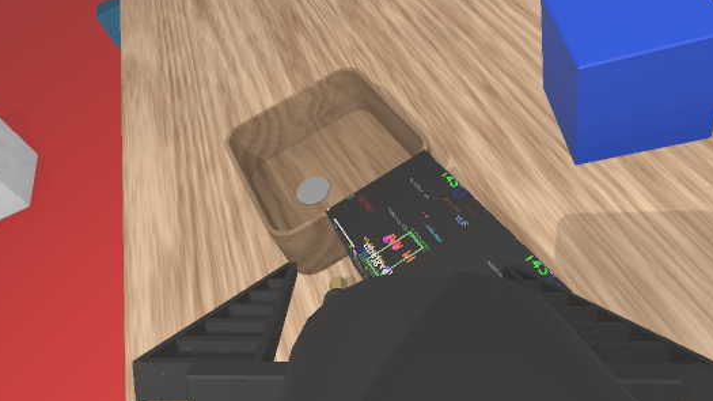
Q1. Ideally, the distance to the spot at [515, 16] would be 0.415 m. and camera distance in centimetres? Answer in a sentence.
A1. The spot at [515, 16] has a depth from the camera of 35.2 cm.

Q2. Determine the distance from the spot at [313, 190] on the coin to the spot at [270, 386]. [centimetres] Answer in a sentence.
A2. The Euclidean distance from the spot at [313, 190] on the coin to the spot at [270, 386] measures 20.6 cm.

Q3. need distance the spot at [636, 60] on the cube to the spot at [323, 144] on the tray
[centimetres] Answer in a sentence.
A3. As the crow flies, the spot at [636, 60] on the cube to the spot at [323, 144] on the tray is 17.1 cm.

